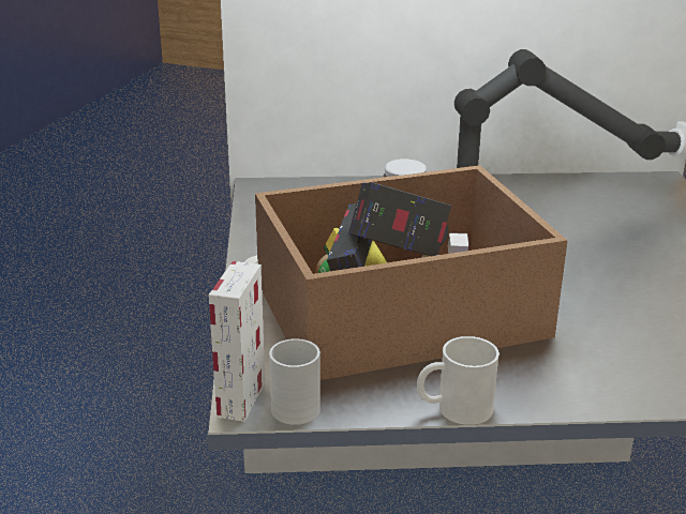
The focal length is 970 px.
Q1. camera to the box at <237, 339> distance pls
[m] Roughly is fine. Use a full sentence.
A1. The box at <237, 339> has a depth from the camera of 1.3 m.

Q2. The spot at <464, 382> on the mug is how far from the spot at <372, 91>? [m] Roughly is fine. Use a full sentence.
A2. A straight line from the spot at <464, 382> on the mug to the spot at <372, 91> would be 0.9 m long.

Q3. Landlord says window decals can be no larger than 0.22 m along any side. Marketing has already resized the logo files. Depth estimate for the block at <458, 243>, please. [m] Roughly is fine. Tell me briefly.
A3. The depth at the block at <458, 243> is 1.5 m.

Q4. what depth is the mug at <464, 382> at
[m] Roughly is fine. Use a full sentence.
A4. Measured from the camera, the mug at <464, 382> is 1.3 m away.

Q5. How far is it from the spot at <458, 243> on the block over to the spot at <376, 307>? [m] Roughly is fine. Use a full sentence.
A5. A string stretched from the spot at <458, 243> on the block to the spot at <376, 307> would measure 0.2 m.

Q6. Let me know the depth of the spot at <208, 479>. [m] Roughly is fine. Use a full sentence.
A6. In camera coordinates, the spot at <208, 479> has a depth of 2.4 m.

